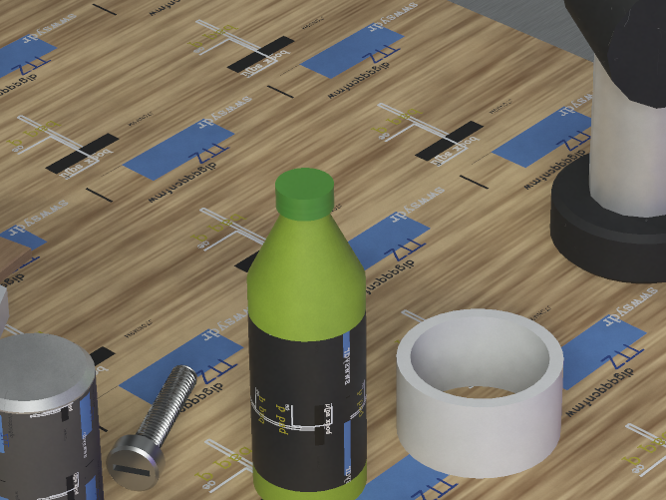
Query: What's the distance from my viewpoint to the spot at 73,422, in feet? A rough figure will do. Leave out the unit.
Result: 5
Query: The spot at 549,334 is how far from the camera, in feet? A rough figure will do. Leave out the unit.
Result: 6
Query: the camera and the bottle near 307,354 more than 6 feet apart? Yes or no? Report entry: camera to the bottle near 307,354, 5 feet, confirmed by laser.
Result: No.
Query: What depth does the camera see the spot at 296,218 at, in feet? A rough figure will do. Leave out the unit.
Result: 5
